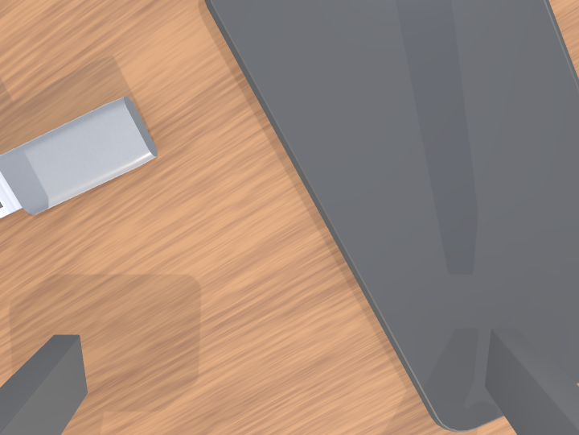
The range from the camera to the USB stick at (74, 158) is 12.8 centimeters.
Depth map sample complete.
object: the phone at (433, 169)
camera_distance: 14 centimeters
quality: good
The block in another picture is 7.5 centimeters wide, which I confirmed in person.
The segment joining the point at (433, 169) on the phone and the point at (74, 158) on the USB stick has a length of 10.5 centimeters.
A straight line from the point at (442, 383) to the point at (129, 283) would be 10.9 centimeters long.
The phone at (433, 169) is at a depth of 14 centimeters.
